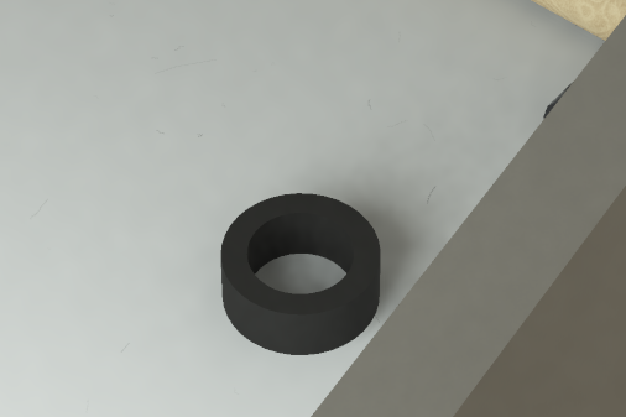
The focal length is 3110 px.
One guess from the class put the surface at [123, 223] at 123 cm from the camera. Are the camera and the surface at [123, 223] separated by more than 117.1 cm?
No.

